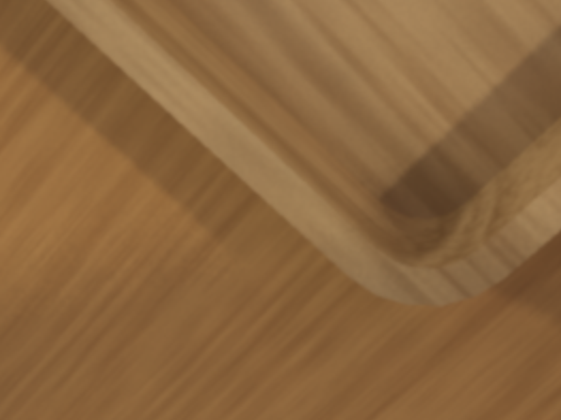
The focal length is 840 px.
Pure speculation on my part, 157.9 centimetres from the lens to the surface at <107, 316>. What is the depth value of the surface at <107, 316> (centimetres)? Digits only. 20.4
